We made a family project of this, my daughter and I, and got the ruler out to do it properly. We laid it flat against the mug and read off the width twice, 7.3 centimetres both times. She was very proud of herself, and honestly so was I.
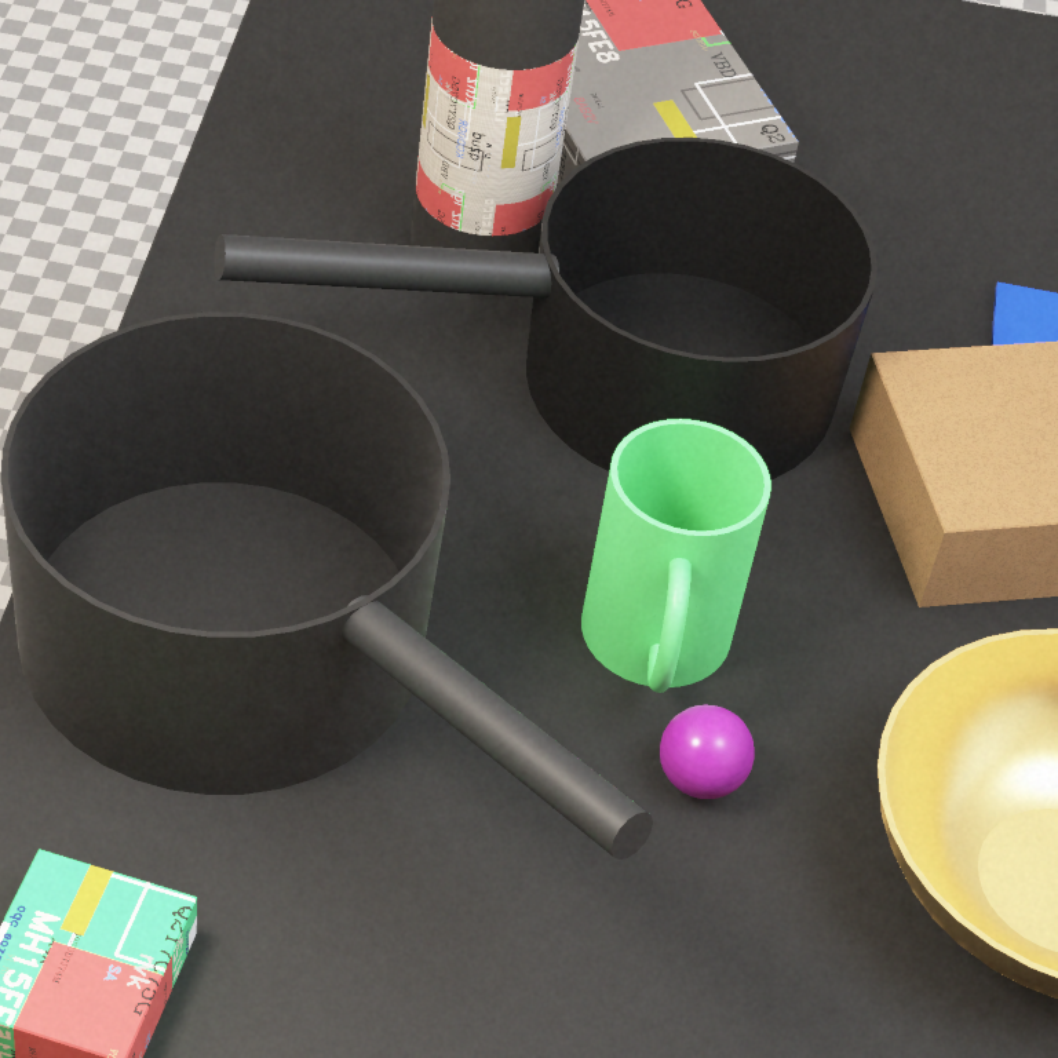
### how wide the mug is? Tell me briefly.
In reality, the mug is 7.3 centimetres wide.

